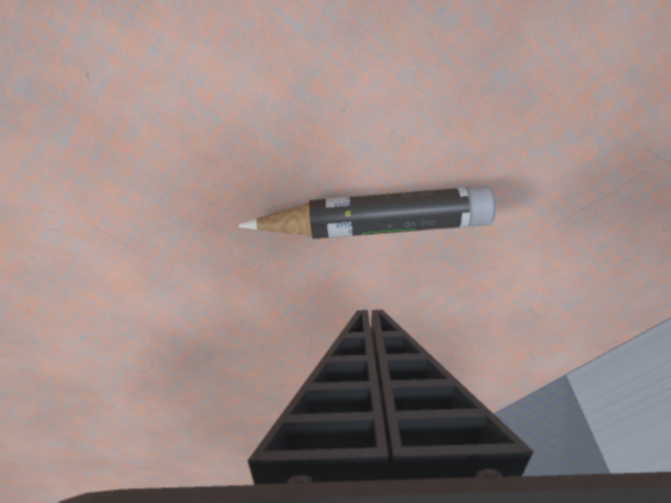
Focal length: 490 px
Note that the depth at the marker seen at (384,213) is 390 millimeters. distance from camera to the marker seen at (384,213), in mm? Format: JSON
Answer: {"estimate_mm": 390}
